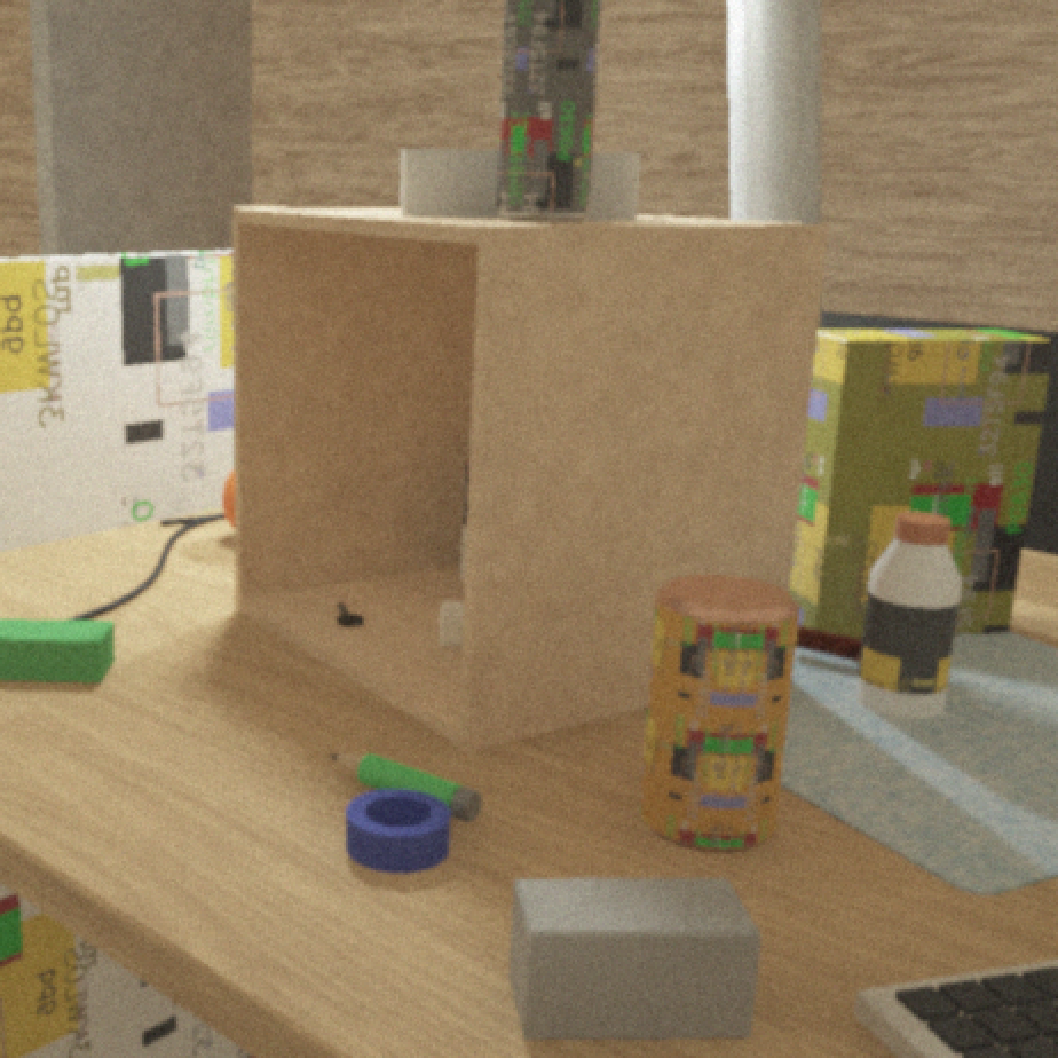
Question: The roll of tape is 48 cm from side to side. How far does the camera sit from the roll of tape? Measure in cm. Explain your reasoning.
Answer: 48 cm can't be right, so I'll go by the picture.
True size ~ 4.8 cm
Endpoints: (346, 831), (449, 831)
Size in pixels = 449 - 346 = 103 px
Focal length ~ 1360 px
Distance = focal length * true size / size in pixels = 1360 * 4.8 / 103 = 63.4 cm
